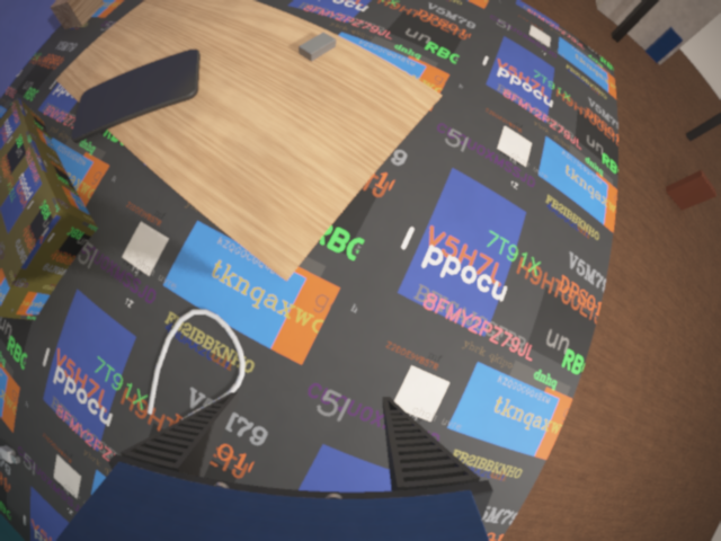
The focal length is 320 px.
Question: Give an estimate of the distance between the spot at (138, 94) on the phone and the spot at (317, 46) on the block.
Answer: 193 mm

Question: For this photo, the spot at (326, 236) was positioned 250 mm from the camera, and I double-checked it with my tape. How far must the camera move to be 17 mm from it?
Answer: That would be 233 mm.

